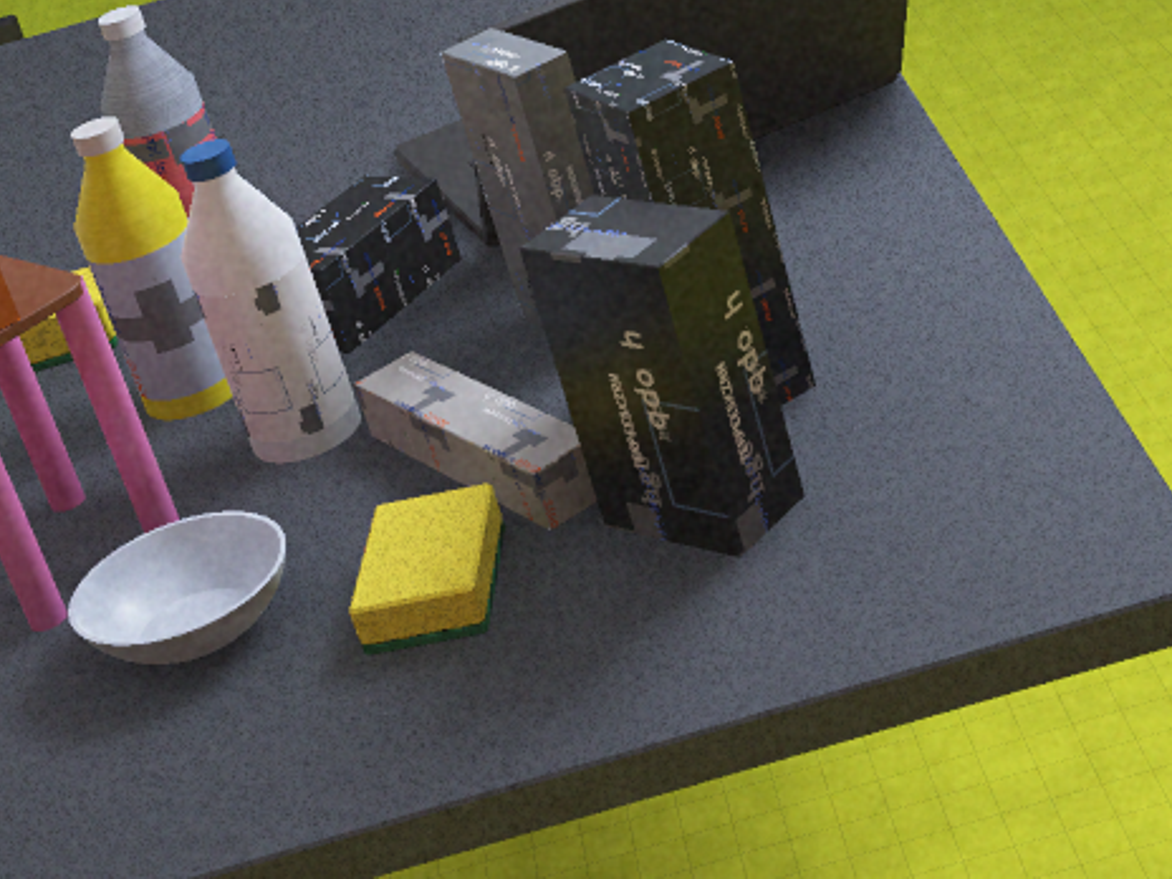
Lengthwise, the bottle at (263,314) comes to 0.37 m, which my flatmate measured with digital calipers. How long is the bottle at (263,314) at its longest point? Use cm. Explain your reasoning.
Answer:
Physical size ≈ 37.0 cm, as given
No estimate is needed, so the answer is 37.0 cm.
